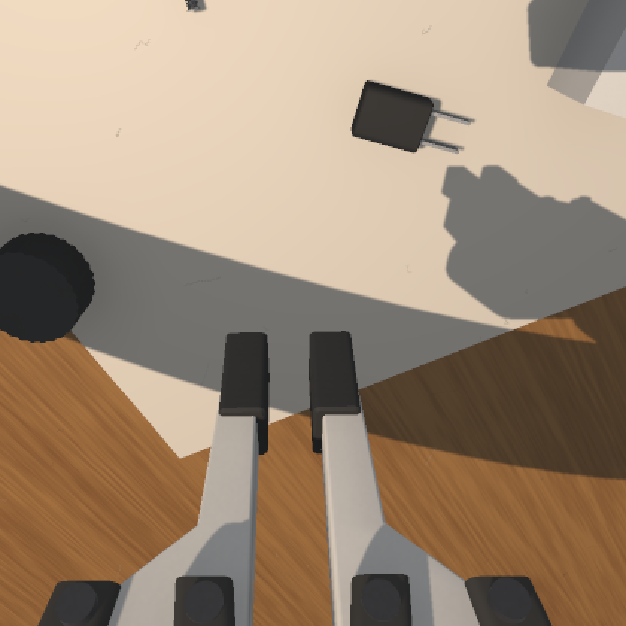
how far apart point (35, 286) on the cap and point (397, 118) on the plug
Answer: 19.1 cm.
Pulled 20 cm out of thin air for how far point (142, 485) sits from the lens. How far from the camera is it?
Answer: 38.3 cm.
